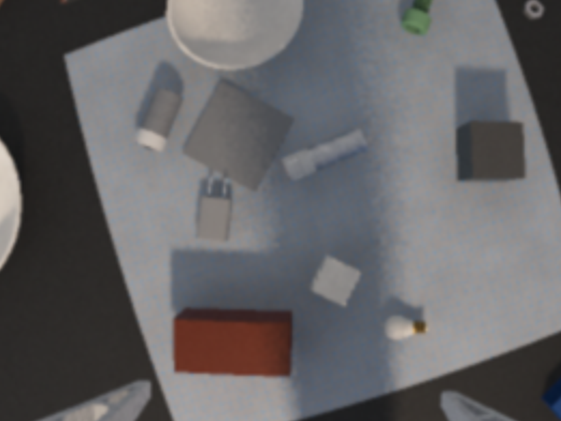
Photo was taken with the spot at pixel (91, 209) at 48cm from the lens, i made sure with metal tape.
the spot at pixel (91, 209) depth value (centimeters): 48
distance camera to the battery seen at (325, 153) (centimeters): 45
